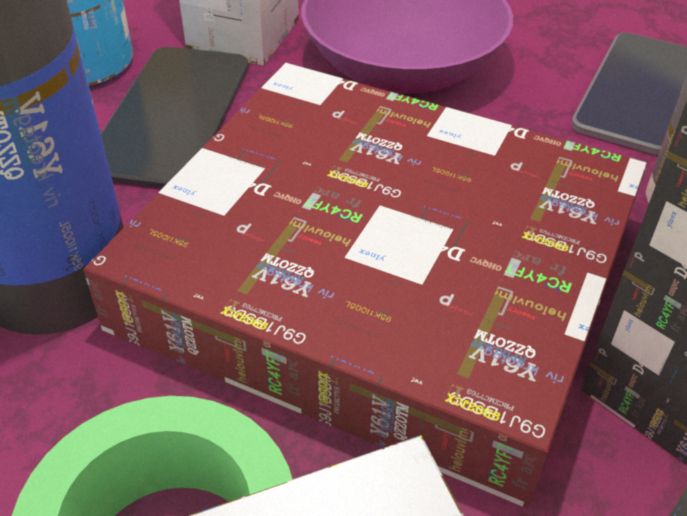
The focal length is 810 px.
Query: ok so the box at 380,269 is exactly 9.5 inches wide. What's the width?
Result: 9.5 inches.
